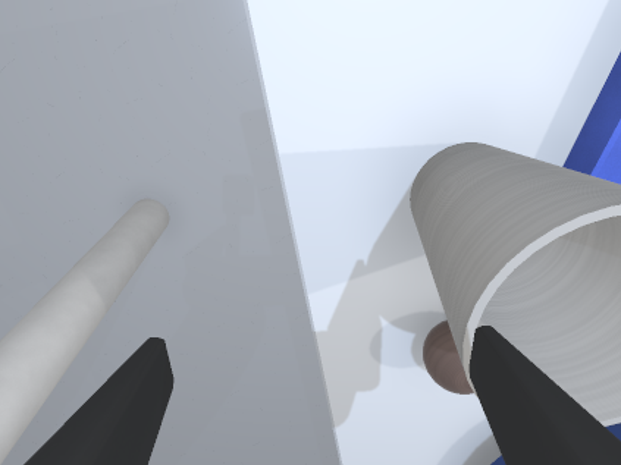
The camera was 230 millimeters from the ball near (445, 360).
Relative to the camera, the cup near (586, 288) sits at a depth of 170 millimeters.
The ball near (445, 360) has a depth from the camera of 230 millimeters.
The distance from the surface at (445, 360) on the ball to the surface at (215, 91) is 810 millimeters.
